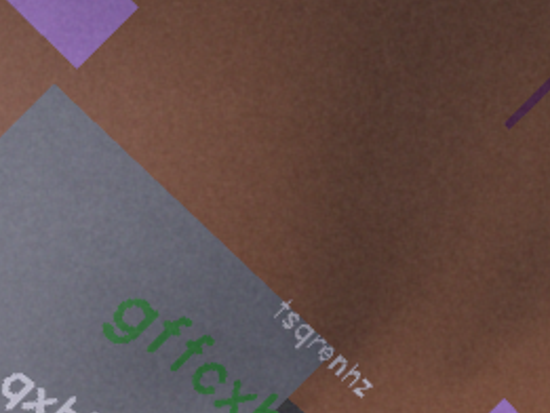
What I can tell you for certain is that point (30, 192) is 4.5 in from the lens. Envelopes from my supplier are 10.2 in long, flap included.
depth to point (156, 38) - 4.5 in.
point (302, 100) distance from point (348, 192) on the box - 0.7 in.
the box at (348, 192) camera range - 5 in.
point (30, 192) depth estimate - 4.5 in.
